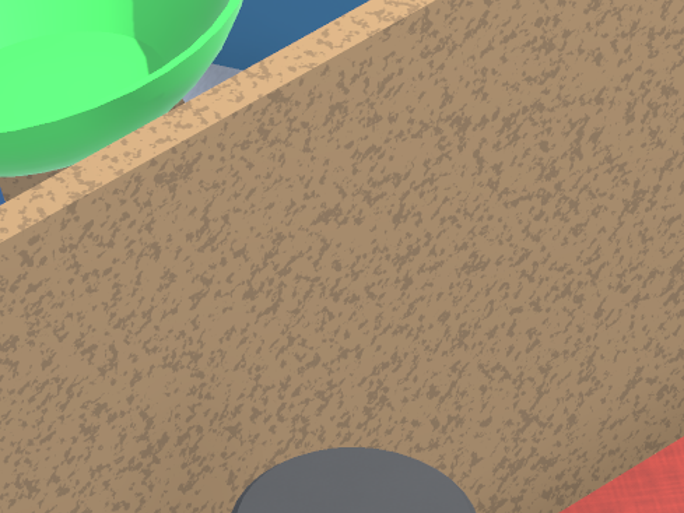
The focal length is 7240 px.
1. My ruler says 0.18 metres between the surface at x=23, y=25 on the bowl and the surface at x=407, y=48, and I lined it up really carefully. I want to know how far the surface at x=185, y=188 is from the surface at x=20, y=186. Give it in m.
0.38 metres
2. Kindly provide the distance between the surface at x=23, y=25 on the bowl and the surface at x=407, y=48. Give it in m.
0.18 metres
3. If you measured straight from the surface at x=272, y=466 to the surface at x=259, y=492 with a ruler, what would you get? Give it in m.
0.09 metres
